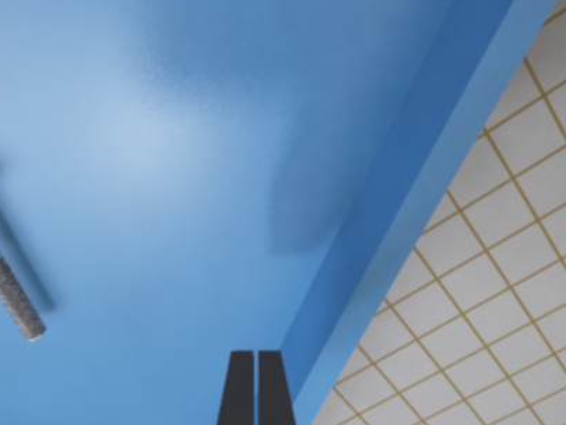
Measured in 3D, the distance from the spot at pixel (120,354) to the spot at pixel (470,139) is 108 mm.
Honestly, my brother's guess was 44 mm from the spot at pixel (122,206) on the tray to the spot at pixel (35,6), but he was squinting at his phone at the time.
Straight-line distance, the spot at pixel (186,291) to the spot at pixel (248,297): 16 mm.
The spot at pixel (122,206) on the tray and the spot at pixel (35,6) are 47 mm apart.
